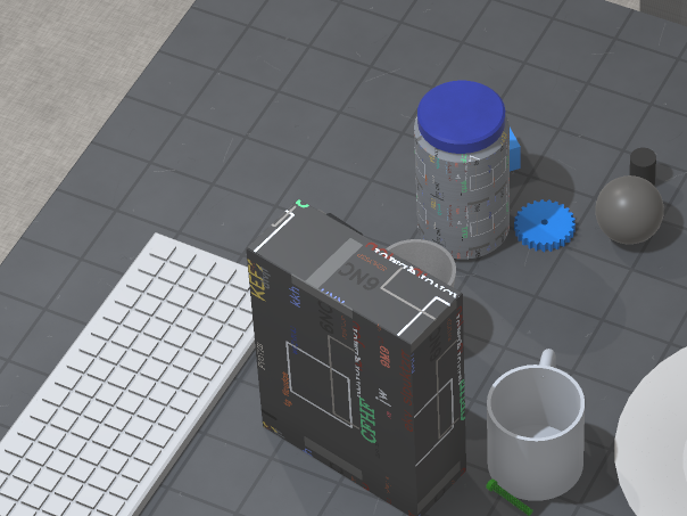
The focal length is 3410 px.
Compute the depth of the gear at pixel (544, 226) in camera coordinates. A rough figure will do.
About 2.8 m.
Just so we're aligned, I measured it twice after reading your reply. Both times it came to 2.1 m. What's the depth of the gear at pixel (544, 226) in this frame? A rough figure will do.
2.1 m.
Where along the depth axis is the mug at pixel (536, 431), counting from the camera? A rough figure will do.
About 2 m.
